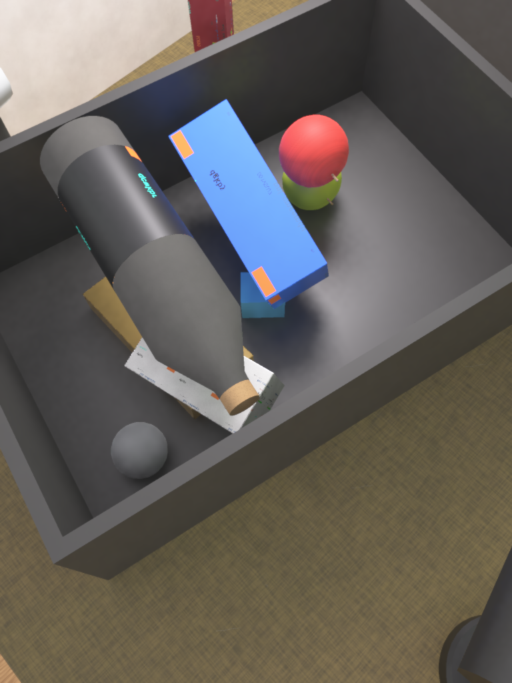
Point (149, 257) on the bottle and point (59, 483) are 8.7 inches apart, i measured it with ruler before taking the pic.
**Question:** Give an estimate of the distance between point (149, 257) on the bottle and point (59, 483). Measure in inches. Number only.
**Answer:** 8.7

